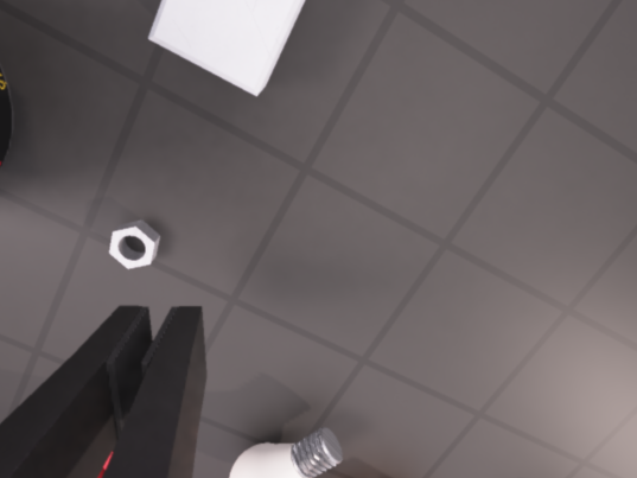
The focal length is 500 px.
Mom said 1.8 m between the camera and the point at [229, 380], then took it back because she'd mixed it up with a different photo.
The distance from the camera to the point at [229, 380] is 0.186 m.
